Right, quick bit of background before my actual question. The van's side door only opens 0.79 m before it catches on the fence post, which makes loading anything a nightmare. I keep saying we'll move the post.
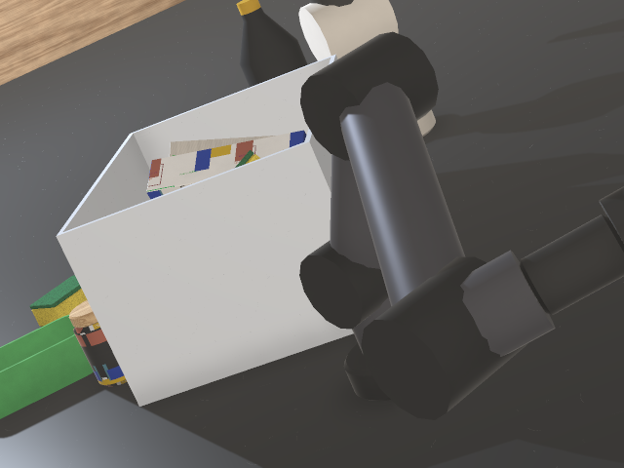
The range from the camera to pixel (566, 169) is 1.82 m.
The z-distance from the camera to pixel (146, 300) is 1.61 m.
